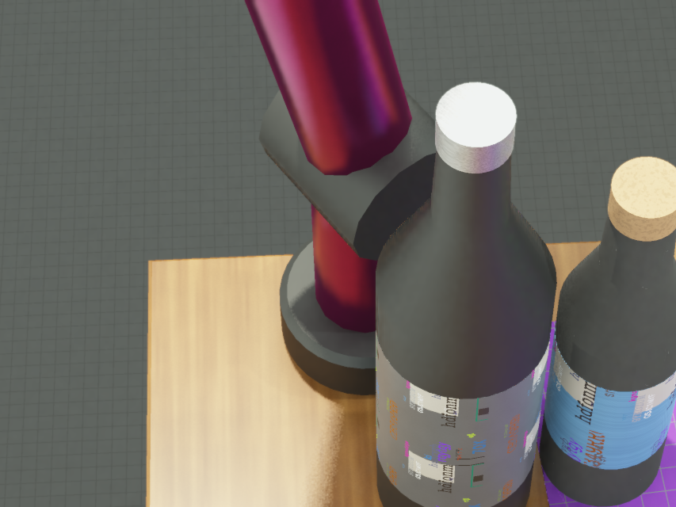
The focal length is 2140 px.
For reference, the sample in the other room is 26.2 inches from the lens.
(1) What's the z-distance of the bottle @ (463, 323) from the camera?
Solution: 34.2 inches
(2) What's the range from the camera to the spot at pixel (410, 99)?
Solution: 38.1 inches
